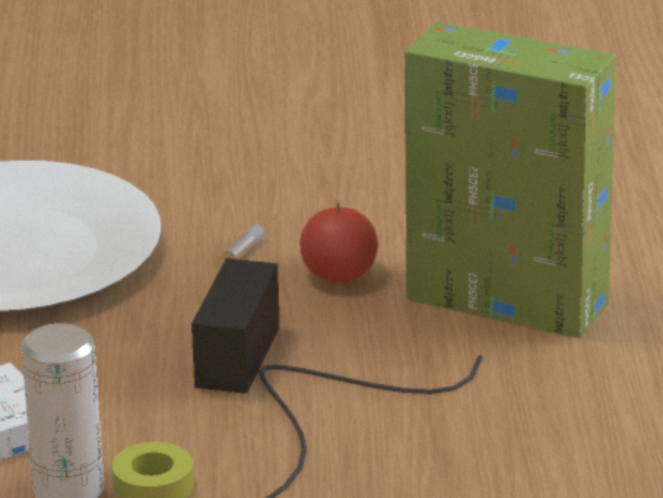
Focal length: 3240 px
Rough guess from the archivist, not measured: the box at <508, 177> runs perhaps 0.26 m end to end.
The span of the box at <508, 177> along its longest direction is 0.23 m.
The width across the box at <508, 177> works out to 0.16 m.
